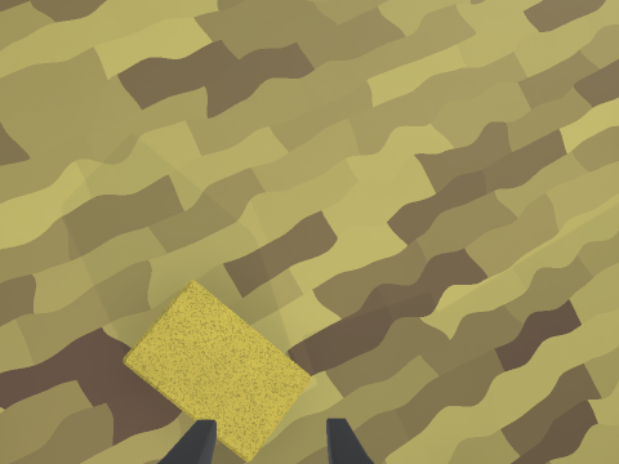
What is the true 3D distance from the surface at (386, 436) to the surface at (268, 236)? 6.7 inches
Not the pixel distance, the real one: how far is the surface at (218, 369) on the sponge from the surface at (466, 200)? 9.4 inches
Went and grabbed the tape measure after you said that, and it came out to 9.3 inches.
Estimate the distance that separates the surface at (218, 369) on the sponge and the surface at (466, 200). 9.3 inches
